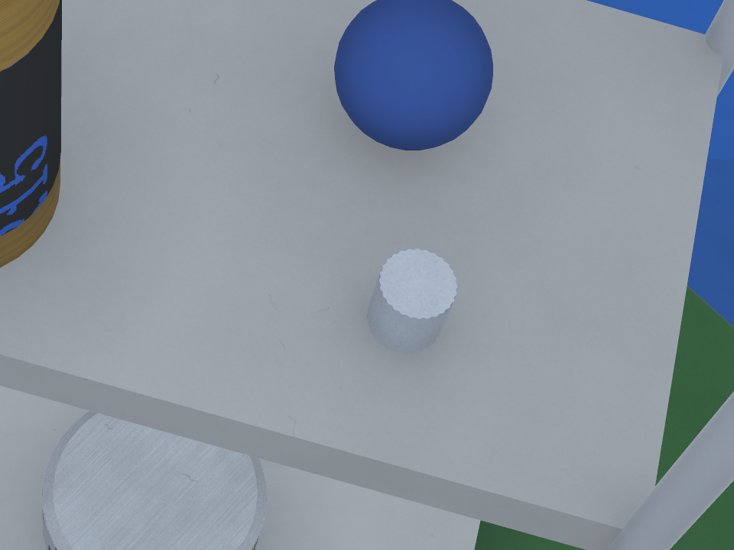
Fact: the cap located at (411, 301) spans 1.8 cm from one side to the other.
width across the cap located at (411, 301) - 1.8 cm
